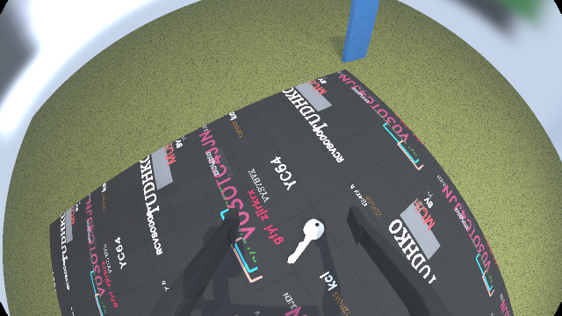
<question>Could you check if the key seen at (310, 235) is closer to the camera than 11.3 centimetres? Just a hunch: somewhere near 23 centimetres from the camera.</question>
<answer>no</answer>
